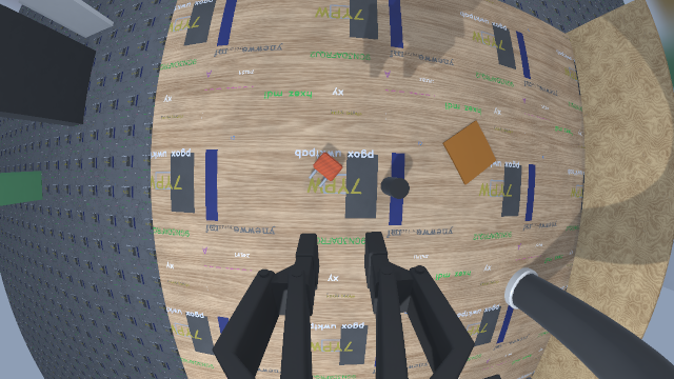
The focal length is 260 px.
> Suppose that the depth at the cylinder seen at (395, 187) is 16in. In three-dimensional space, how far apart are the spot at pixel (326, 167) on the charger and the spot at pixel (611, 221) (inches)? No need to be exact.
30in
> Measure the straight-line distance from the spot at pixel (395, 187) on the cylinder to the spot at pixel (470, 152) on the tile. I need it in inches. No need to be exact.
8in
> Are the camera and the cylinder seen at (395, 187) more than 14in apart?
Yes
